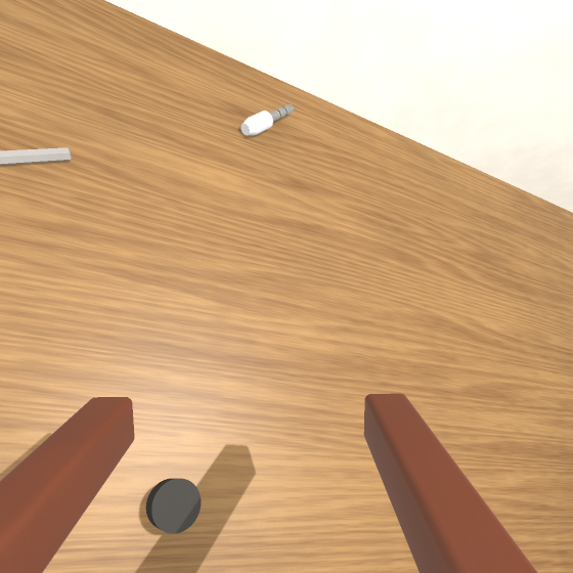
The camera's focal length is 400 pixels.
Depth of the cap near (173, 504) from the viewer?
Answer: Roughly 0.16 m.
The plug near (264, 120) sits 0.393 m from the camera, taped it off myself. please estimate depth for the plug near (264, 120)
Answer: 0.393 m.
